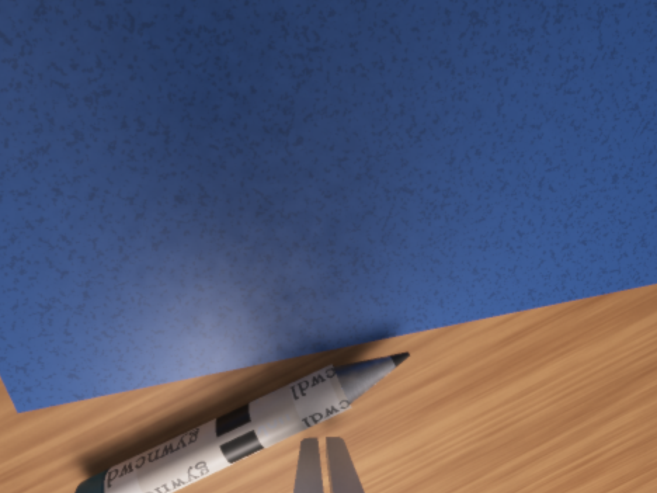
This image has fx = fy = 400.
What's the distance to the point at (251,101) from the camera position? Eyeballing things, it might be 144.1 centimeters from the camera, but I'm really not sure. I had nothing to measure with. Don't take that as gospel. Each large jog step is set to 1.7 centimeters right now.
Somewhere near 9 centimeters.
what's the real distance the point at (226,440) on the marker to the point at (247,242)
Close to 5.7 centimeters.
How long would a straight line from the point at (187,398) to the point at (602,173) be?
They're about 13.9 centimeters apart.
